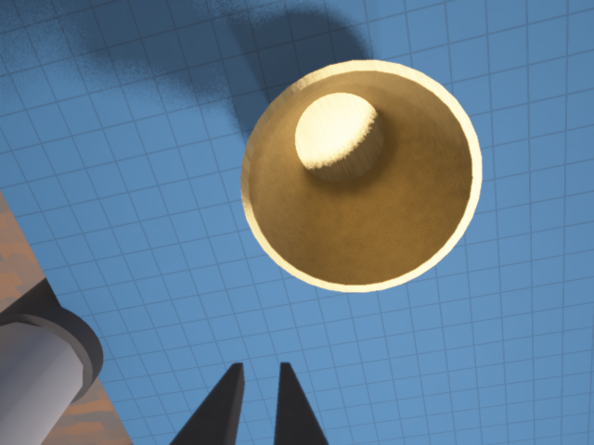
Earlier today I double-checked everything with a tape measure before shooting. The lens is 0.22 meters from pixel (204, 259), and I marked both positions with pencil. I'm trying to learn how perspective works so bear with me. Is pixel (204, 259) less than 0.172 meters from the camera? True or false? false
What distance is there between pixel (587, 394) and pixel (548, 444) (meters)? about 0.046 meters
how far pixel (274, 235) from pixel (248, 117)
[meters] about 0.088 meters
